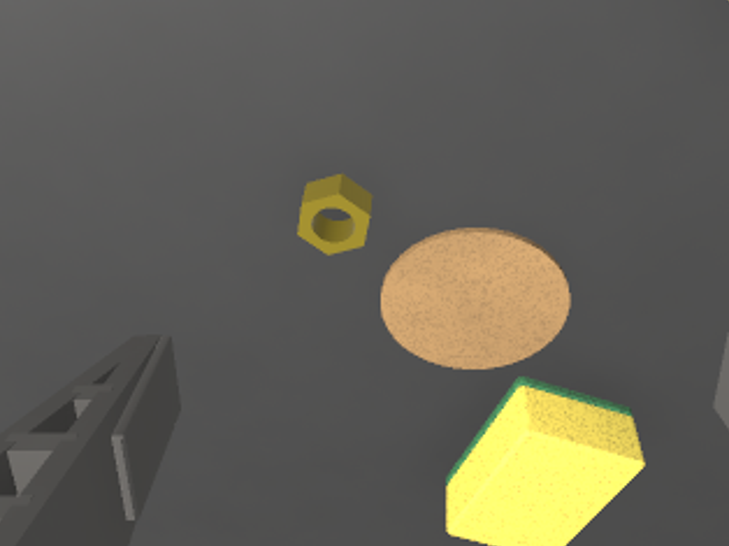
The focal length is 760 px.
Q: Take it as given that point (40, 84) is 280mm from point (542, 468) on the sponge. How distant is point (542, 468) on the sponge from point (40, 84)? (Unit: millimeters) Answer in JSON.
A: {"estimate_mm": 280}
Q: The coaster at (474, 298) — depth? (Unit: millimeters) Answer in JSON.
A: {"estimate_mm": 345}
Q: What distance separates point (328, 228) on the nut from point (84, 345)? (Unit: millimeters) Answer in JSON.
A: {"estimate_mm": 155}
